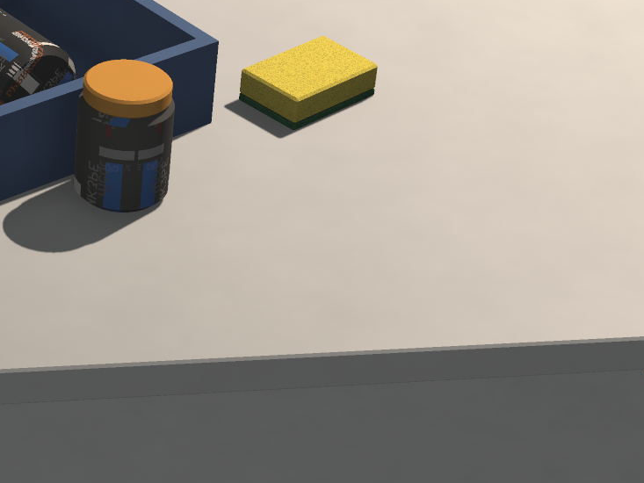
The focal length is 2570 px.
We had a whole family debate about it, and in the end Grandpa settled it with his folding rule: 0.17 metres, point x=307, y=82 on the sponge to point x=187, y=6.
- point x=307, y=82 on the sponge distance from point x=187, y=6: 0.17 metres
